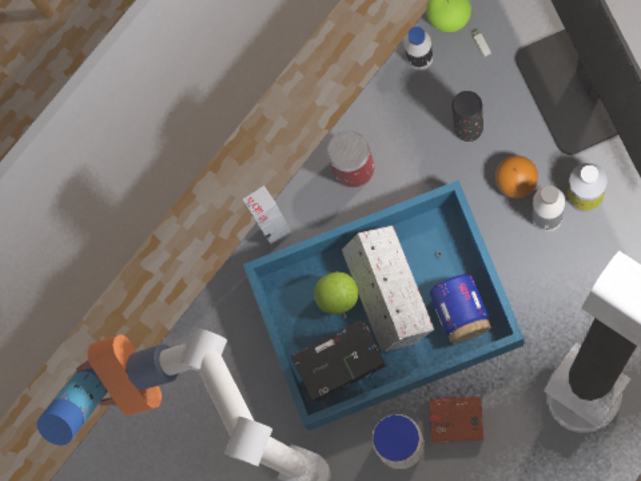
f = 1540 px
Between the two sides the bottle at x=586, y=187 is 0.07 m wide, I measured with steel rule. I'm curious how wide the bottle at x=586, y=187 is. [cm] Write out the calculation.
Real size = 7.0 cm (from the question)
Answer: 7.0 cm
